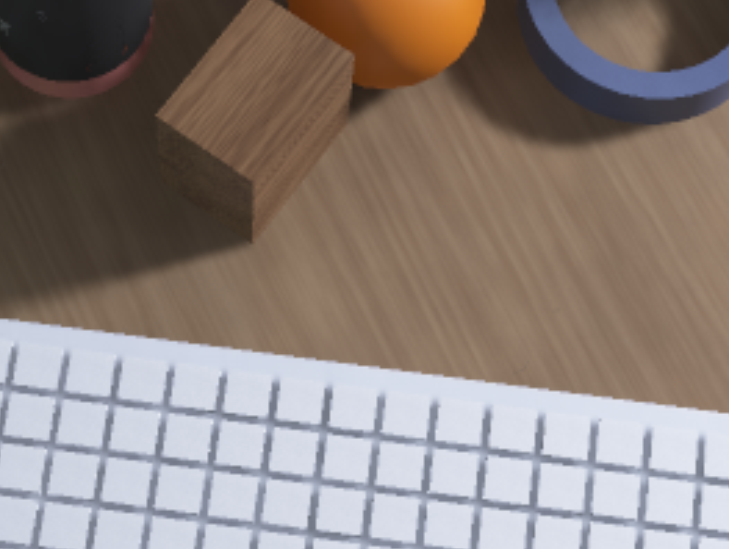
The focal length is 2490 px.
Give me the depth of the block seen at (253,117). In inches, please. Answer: Its depth is about 34.6 in.
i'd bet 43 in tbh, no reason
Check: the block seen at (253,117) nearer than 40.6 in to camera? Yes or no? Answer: yes
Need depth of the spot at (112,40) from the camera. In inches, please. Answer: It's roughly 35.9 in from the lens.
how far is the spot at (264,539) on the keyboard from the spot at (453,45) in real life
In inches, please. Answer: I'd say 7.6 in.
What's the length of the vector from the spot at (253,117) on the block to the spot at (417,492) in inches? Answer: Estimated: 5.7 in.
